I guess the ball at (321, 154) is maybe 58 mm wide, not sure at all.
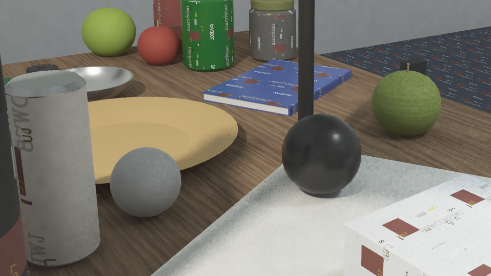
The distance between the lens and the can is 430 mm.
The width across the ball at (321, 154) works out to 64 mm.
